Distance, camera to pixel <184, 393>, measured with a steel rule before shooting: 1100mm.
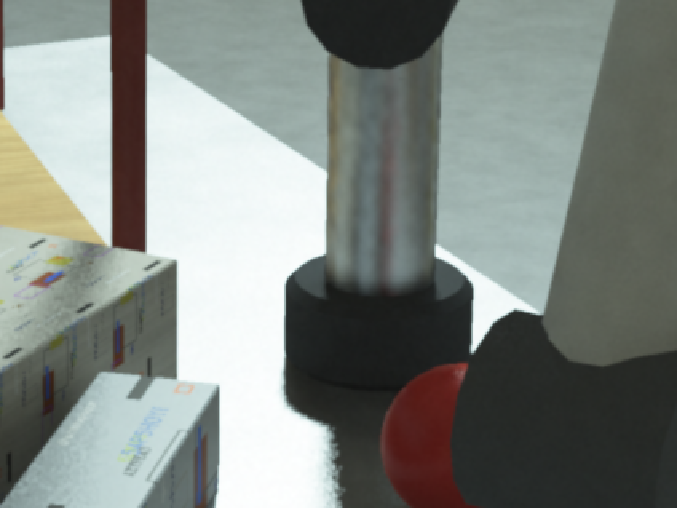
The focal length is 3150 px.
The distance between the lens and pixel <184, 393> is 1100mm.
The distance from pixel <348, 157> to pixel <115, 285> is 105mm.
